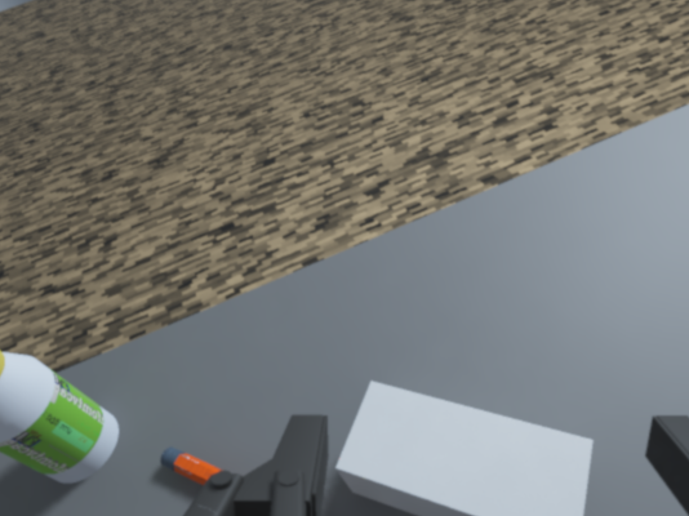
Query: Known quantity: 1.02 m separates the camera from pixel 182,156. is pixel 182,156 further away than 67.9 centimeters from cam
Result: yes
